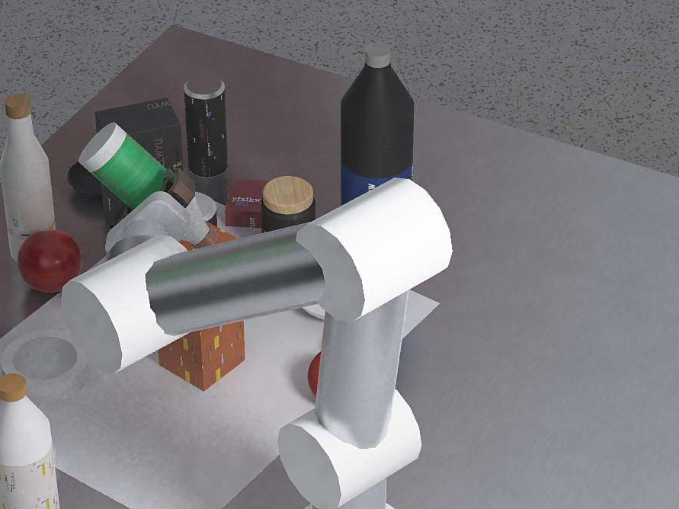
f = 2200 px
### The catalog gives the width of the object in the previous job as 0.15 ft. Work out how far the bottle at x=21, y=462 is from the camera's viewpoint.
Somewhere near 7.5 ft.

